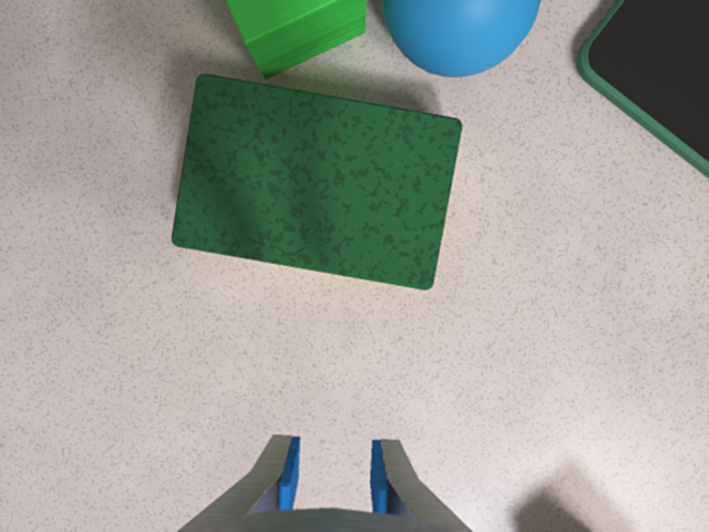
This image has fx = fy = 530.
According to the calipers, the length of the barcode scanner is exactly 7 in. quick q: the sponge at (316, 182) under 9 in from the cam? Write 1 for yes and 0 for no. 1
